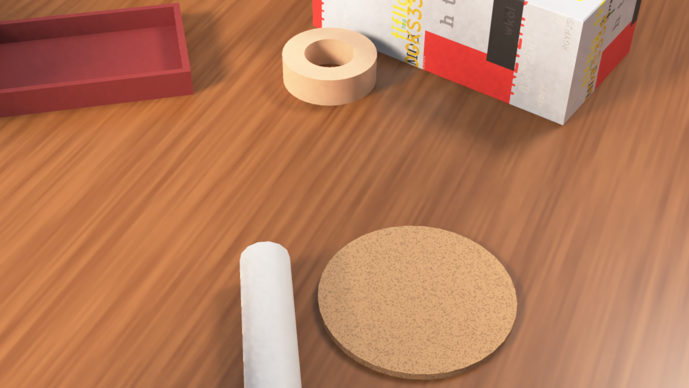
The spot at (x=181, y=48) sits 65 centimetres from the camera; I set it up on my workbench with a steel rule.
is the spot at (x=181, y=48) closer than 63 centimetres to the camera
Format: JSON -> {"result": false}
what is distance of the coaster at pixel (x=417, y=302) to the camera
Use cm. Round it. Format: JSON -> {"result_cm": 50}
